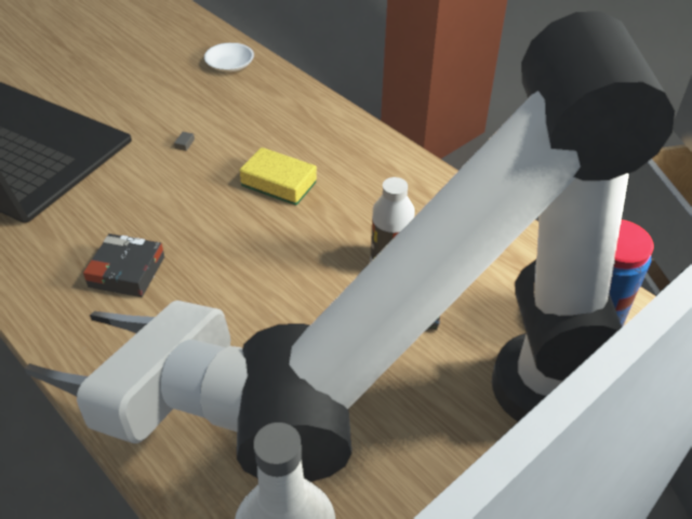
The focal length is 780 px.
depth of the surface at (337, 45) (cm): 289.6
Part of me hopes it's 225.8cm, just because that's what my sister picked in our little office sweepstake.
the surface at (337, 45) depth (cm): 289.6
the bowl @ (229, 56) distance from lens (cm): 137.3
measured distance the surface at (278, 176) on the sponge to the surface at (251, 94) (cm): 26
